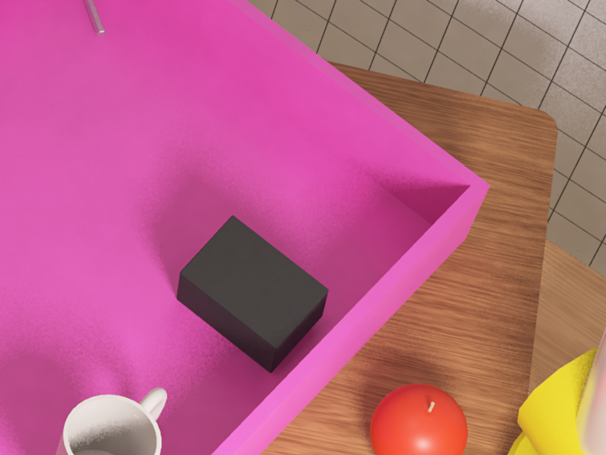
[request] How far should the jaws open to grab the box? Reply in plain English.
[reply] Edge to edge, the box spans 0.1 m.
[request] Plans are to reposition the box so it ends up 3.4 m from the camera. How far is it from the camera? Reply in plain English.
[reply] The depth at the box is 2.42 m.
